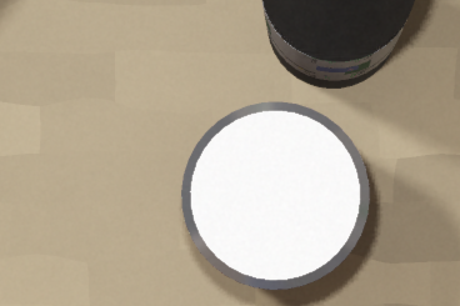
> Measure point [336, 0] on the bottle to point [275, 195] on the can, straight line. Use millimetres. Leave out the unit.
100
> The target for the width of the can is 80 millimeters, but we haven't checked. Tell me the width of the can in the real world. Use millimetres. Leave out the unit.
73
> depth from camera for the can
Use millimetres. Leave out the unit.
675
